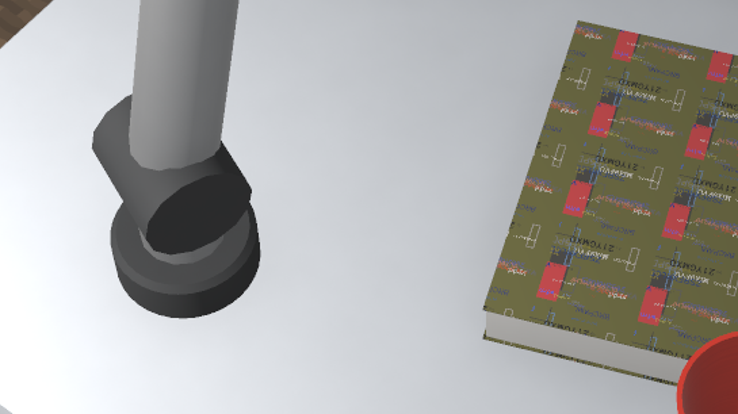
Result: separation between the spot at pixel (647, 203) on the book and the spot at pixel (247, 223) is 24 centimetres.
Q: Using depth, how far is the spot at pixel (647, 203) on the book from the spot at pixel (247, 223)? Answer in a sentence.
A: As the crow flies, the spot at pixel (647, 203) on the book to the spot at pixel (247, 223) is 24 centimetres.
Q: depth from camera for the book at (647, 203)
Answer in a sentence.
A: The z-distance from the camera to the book at (647, 203) is 137 centimetres.
